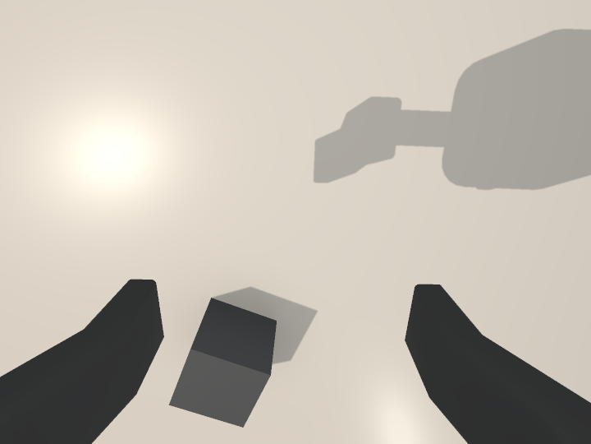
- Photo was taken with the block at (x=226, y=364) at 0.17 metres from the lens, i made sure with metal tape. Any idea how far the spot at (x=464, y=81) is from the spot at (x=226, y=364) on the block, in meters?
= 0.167
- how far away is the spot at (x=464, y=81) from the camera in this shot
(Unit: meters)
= 0.155
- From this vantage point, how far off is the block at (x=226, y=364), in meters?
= 0.17
